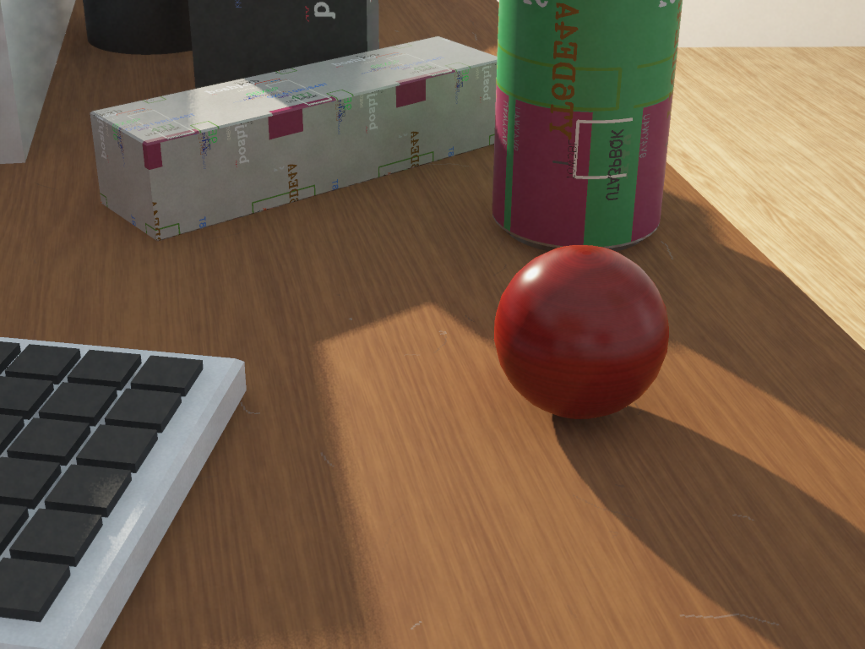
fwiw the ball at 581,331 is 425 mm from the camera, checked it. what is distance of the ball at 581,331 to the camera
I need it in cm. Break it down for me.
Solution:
Depth ≈ 42.5 cm (as stated)
Answer: 42.5 cm
